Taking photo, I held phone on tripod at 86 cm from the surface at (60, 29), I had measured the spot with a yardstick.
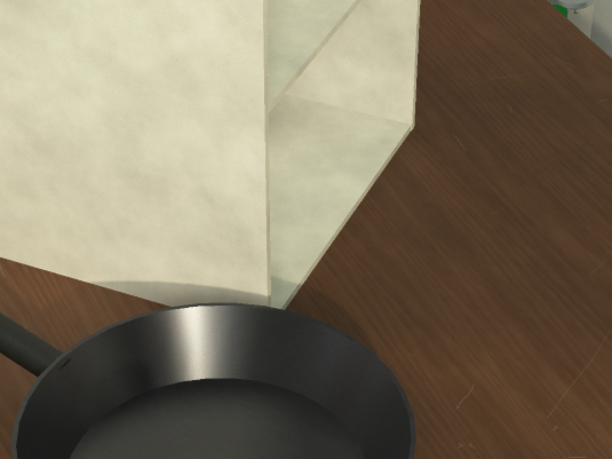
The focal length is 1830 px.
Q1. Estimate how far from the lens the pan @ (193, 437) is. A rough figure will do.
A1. 85 cm

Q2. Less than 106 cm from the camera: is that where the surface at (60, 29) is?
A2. yes

